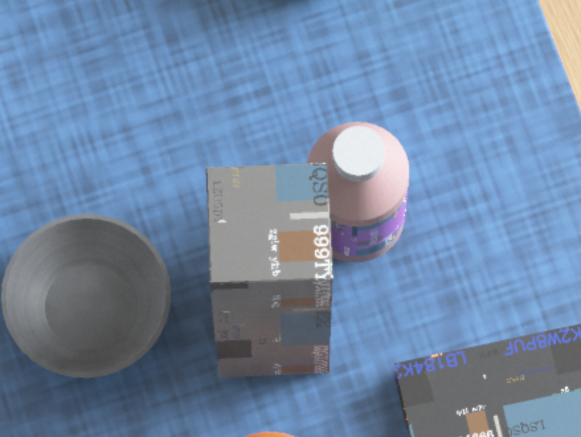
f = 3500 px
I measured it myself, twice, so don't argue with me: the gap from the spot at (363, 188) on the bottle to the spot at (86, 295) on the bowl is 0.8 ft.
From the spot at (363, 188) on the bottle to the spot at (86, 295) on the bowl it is 0.8 ft.
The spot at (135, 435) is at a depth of 8.4 ft.
